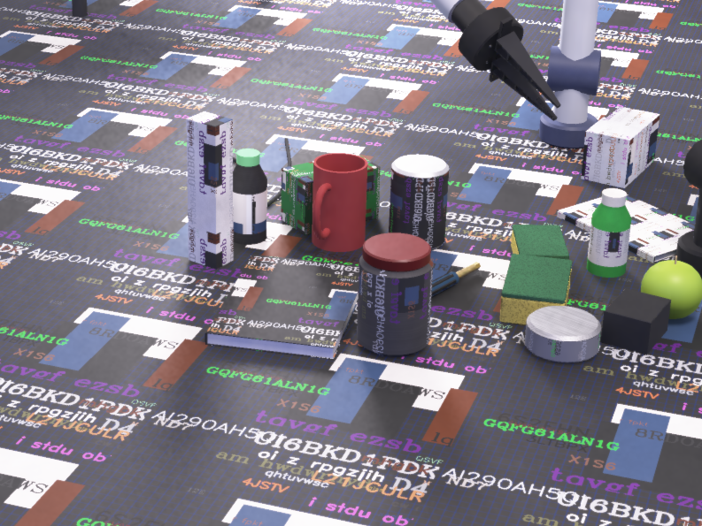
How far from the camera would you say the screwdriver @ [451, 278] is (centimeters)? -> ~197 cm
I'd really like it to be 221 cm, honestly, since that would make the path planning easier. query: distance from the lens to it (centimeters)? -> ~197 cm
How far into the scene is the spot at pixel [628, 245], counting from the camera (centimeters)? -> ~201 cm
